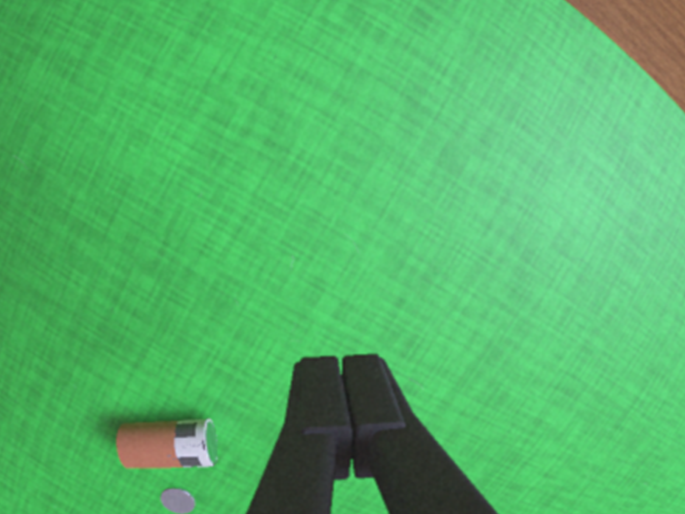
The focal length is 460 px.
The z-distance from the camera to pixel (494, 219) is 22.8 cm.
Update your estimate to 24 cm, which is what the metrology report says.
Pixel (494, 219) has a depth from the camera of 24 cm.
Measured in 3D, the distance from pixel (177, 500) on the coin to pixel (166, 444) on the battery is 6.8 cm.
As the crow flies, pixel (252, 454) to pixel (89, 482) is 11.9 cm.
